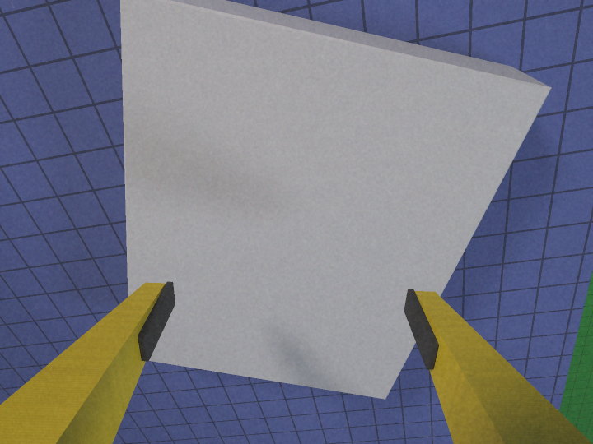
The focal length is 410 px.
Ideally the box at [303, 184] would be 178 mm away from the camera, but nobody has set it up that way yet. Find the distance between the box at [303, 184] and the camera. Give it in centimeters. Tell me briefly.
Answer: Estimated at 15.9 centimeters.
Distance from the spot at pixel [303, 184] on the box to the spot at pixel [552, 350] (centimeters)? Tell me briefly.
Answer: Roughly 20.5 centimeters in a straight line.
